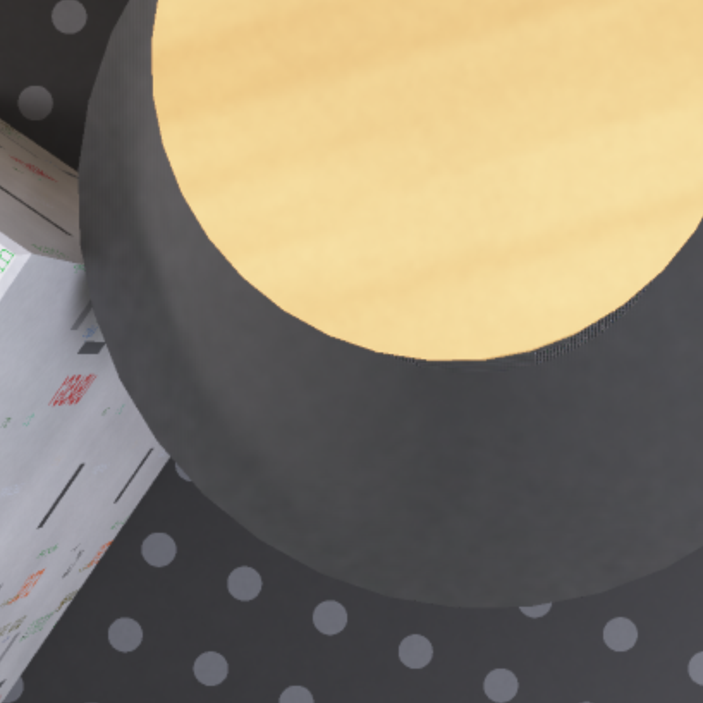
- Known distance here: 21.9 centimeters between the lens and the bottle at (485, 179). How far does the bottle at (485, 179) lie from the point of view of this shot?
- The depth is 21.9 centimeters.
